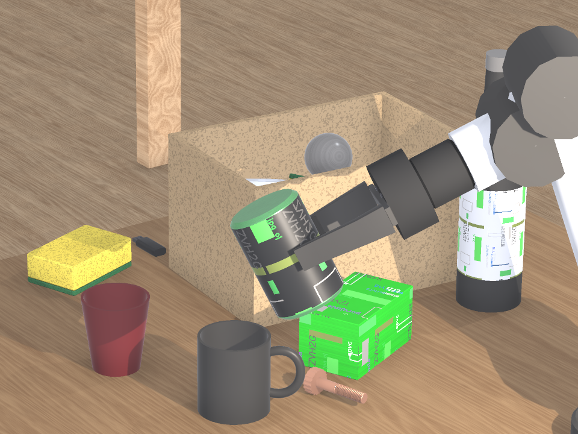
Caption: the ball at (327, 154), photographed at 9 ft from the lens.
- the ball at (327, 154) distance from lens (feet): 9
